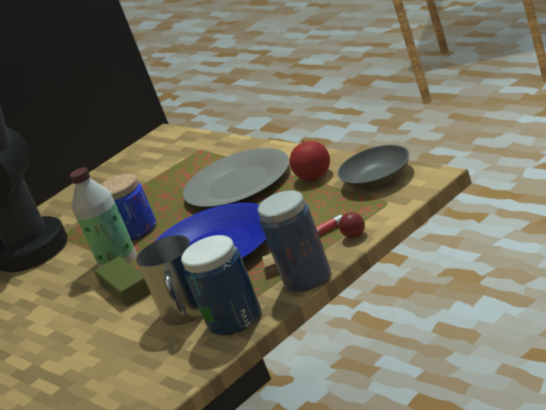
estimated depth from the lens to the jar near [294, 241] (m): 1.79
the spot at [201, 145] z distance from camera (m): 2.44
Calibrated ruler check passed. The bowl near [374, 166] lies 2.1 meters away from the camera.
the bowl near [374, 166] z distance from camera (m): 2.1
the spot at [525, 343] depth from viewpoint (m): 2.71
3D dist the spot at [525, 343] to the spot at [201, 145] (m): 0.84
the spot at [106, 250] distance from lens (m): 2.07
